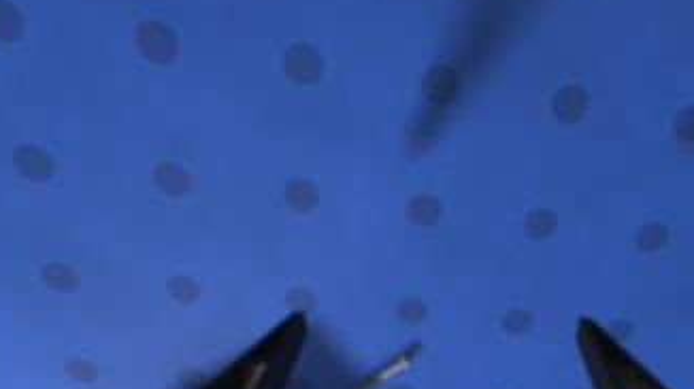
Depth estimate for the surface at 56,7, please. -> roughly 18.3 centimetres
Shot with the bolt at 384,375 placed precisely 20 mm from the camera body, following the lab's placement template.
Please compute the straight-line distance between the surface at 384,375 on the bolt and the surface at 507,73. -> roughly 13.6 centimetres
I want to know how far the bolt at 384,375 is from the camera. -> 20 mm can't be right. It looks like about 20.5 centimetres.
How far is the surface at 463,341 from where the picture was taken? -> roughly 19.9 centimetres
